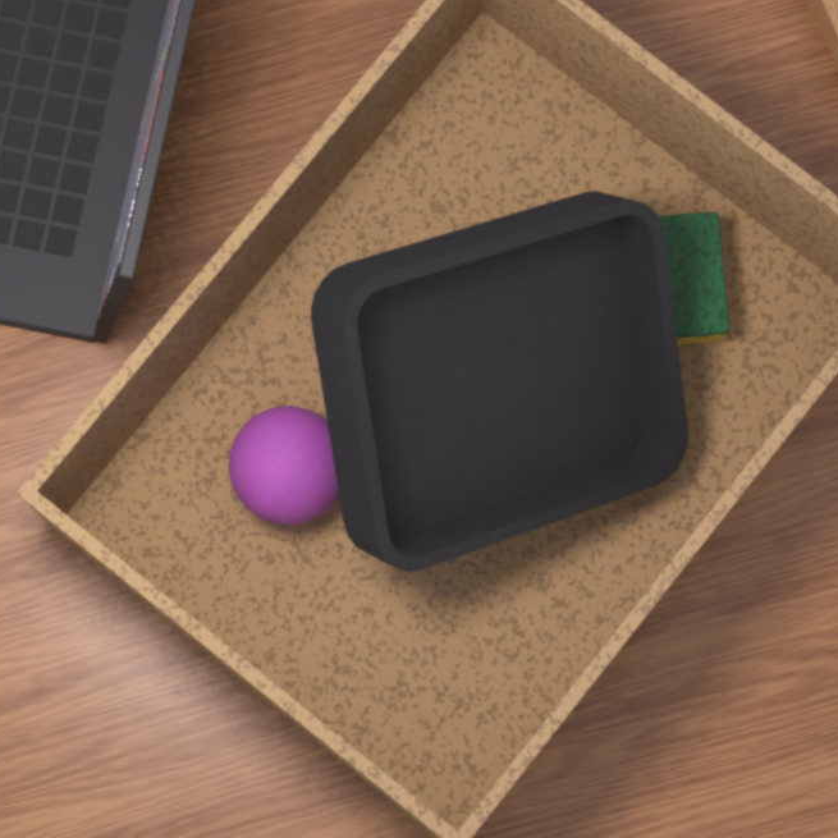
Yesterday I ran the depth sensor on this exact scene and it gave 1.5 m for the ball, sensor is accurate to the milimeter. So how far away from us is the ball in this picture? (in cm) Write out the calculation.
Distance from the camera: about 150.0 cm (from the question)
So the depth is 150.0 cm.
